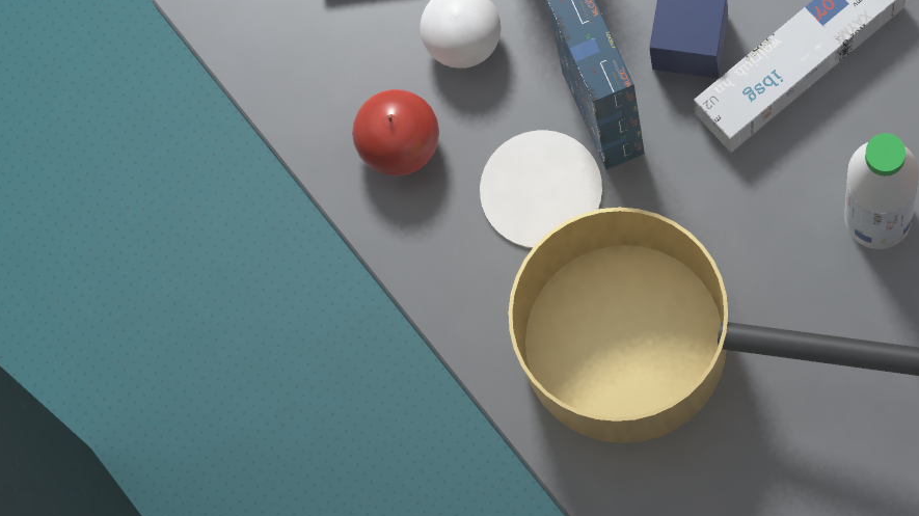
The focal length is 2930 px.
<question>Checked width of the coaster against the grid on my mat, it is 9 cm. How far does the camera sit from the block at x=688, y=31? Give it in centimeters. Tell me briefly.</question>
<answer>Depth: 217 cm.</answer>
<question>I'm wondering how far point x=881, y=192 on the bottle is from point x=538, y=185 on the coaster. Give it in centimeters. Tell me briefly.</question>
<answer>Straight line: 28 cm.</answer>
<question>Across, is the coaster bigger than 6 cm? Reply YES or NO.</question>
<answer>YES</answer>
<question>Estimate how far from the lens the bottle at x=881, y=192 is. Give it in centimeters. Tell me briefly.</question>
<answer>204 cm.</answer>
